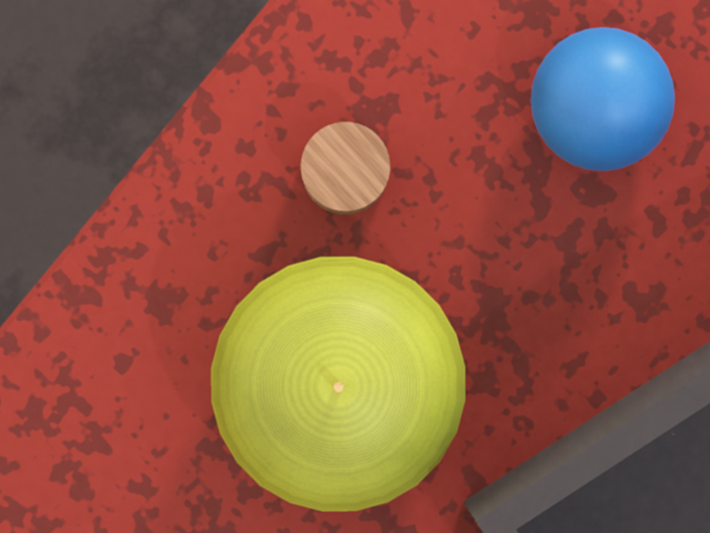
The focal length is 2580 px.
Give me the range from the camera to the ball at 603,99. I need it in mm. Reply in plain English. Roughly 752 mm from the viewpoint.
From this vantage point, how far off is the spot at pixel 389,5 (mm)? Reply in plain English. Approximately 795 mm.
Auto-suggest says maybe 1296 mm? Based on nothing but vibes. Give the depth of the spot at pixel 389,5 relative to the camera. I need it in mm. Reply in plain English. It's roughly 795 mm from the lens.
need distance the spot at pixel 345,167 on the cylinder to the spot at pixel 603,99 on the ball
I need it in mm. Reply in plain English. Close to 79 mm.
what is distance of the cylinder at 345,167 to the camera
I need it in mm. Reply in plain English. 768 mm from the camera.
